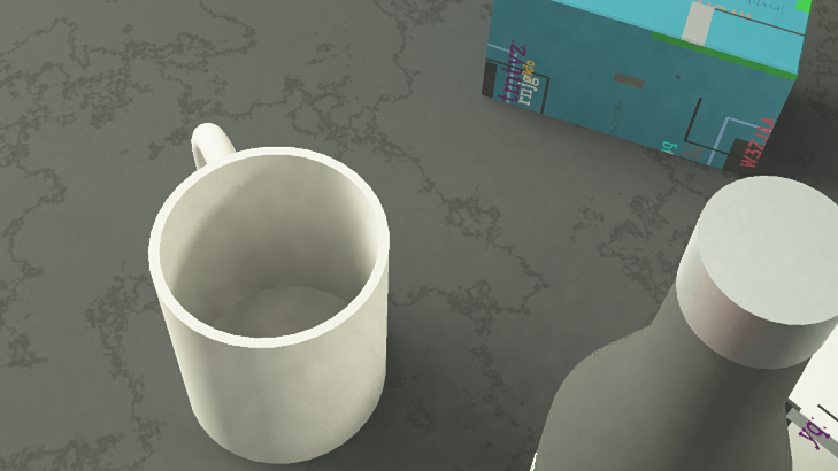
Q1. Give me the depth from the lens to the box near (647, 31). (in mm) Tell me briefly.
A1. That's 445mm.

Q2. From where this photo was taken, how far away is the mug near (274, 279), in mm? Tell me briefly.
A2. The mug near (274, 279) sits about 426mm away.

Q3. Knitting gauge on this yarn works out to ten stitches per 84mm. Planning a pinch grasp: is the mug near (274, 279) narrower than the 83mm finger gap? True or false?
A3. True

